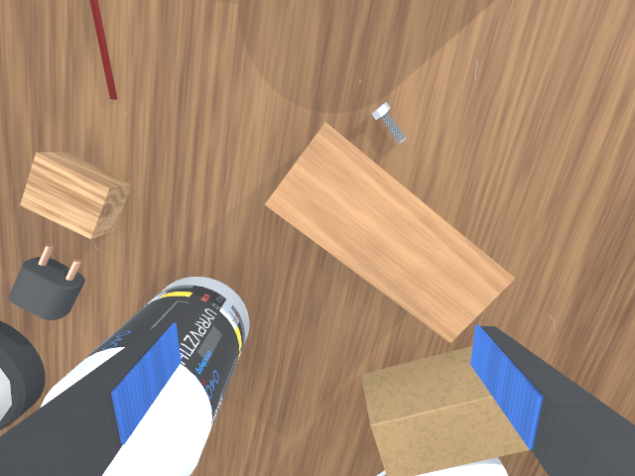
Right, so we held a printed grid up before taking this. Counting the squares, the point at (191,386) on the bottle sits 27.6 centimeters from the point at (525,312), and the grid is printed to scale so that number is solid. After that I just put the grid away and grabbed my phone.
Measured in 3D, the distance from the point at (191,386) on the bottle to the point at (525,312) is 27.6 centimeters.
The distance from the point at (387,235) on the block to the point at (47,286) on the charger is 26.4 centimeters.
